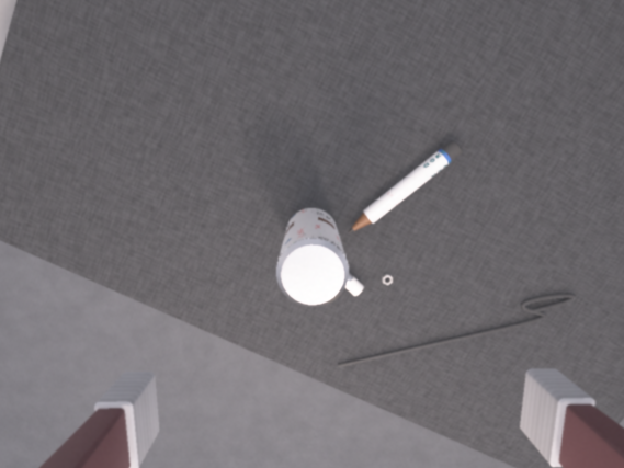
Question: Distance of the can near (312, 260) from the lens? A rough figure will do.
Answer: Depth: 27 cm.

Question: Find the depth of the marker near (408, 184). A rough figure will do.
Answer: Roughly 38 cm.

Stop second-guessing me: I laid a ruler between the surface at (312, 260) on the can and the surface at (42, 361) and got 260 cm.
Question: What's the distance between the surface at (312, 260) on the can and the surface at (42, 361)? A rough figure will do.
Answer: Straight line: 260 cm.

